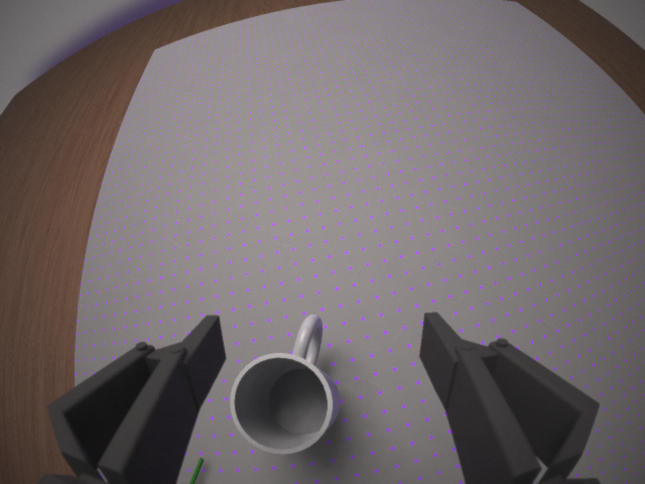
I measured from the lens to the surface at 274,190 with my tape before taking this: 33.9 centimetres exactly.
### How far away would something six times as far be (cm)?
203.4

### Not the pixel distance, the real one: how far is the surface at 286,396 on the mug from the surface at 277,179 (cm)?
22.5

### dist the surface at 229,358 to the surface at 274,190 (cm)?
18.2

